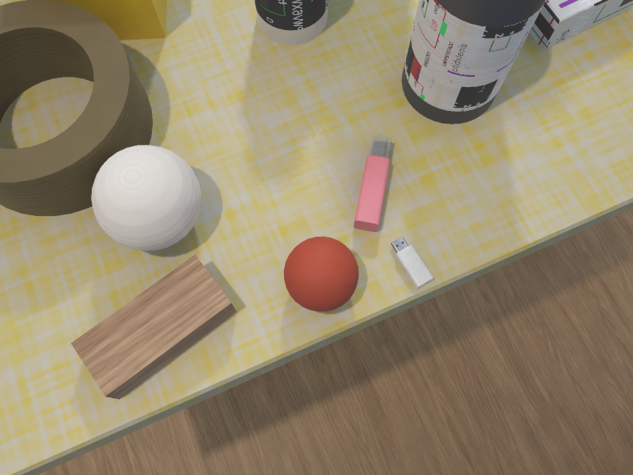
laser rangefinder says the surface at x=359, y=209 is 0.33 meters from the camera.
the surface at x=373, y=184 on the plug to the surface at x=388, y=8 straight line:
0.135 meters
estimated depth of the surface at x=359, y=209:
0.33 meters
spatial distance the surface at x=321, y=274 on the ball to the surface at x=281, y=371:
0.664 meters
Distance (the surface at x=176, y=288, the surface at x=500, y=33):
0.205 meters
